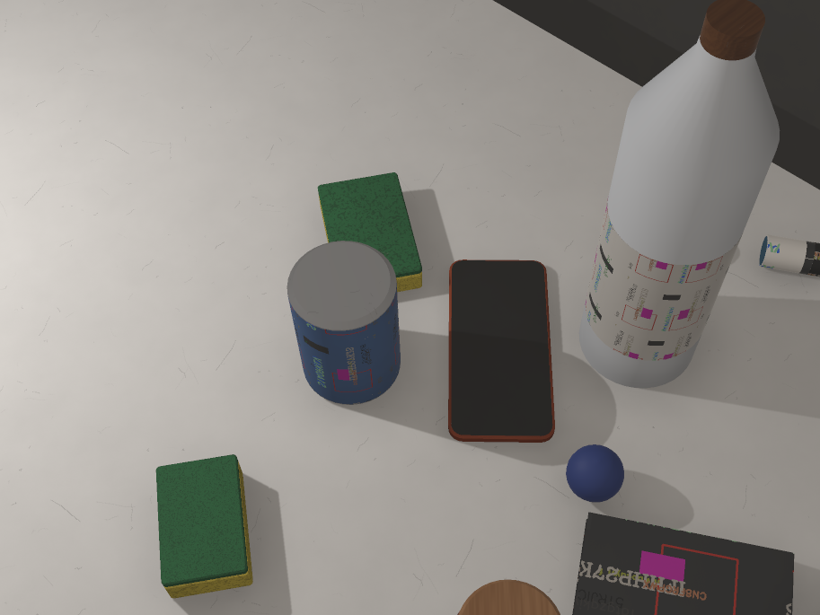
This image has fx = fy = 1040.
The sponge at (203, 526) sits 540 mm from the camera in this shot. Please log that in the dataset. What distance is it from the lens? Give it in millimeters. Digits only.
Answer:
540
